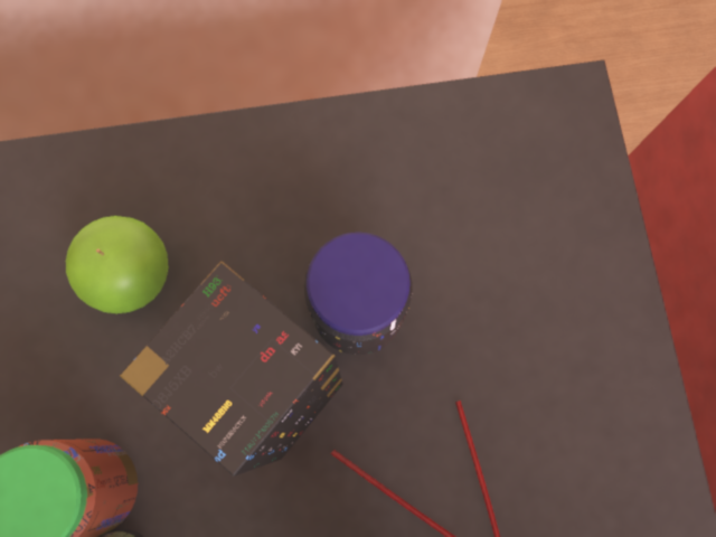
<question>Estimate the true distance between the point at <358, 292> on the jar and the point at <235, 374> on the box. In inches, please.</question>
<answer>5.8</answer>
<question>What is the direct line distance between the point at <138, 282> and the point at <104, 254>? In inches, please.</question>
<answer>1.3</answer>
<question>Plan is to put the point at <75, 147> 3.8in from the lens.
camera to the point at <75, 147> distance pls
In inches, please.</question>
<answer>25.1</answer>
